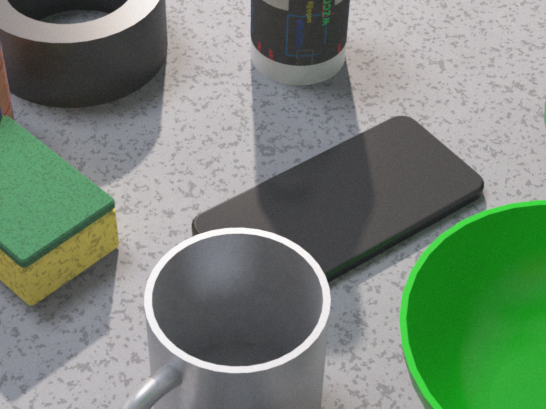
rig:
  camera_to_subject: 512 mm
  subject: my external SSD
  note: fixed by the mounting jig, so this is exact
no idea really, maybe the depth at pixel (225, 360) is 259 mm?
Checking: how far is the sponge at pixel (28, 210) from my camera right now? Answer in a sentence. I'd estimate 593 mm.
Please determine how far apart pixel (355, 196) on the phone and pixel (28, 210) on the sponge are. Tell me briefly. Approximately 172 mm.
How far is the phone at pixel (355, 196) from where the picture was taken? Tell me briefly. Maybe 643 mm.
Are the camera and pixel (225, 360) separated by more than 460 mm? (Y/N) Y
